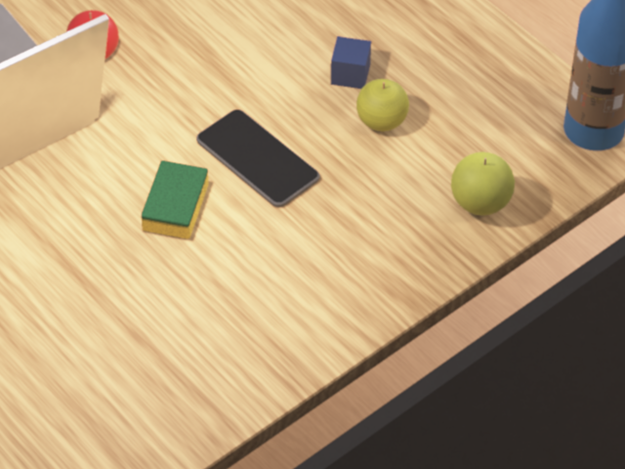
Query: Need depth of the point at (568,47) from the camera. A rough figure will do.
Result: Somewhere near 3.7 m.
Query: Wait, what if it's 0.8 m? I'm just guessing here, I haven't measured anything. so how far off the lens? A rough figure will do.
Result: About 3.7 m.
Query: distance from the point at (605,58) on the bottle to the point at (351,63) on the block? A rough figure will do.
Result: Estimated: 0.3 m.
